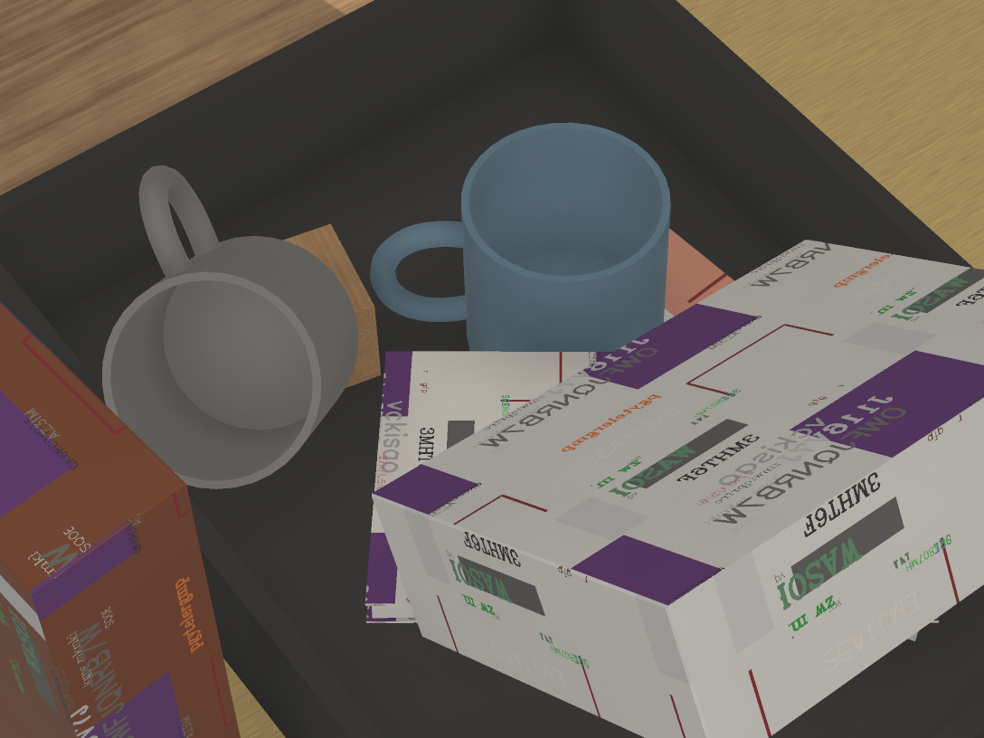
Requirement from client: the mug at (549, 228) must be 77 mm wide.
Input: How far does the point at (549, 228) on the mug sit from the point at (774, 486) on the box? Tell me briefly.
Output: approx 294 mm
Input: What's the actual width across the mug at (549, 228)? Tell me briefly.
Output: About 107 mm across.
